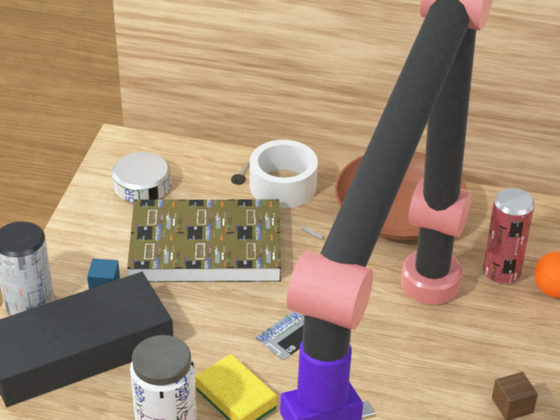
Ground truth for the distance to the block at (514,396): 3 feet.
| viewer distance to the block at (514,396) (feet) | 3 |
